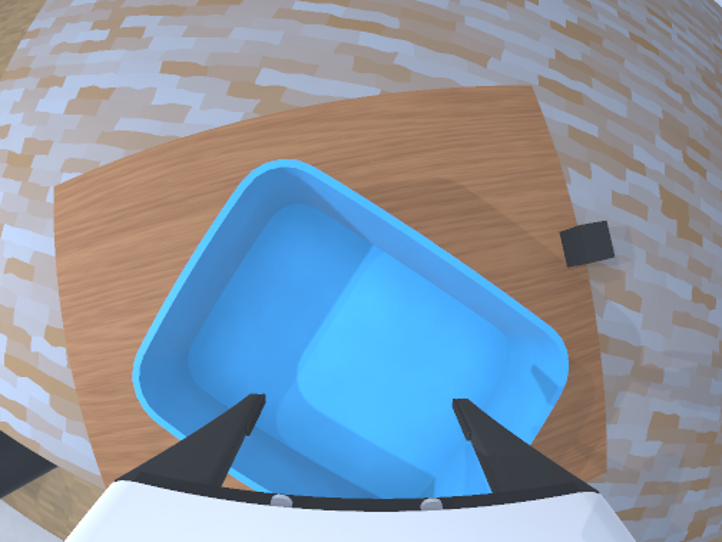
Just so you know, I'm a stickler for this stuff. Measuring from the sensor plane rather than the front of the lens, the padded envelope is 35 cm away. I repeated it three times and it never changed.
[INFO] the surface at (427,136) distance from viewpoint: 32 cm
